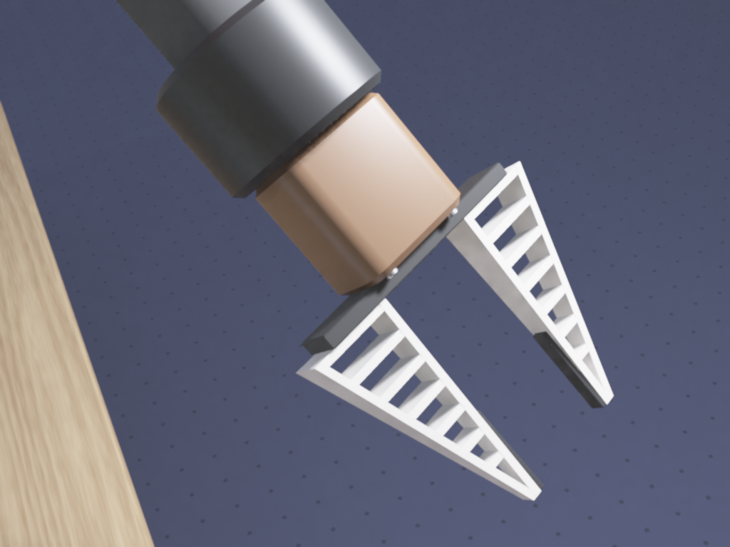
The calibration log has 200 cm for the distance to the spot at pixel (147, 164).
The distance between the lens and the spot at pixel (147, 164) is 200 cm.
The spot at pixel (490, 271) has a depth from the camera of 33.3 cm.
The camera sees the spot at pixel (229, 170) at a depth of 29 cm.
